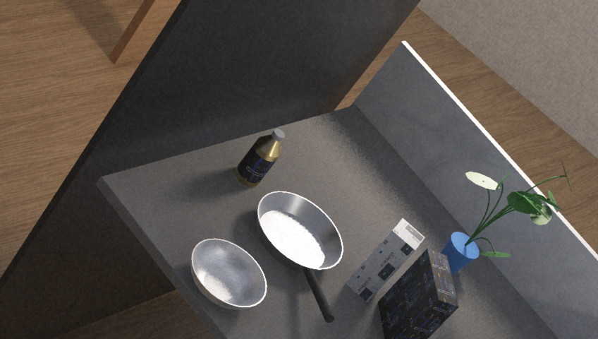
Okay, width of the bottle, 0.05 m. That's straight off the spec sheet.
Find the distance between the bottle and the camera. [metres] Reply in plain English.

The bottle is at a depth of 2.4 m.

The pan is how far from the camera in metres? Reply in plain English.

The distance from the camera to the pan is 2.41 m.

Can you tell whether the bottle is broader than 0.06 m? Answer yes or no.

no

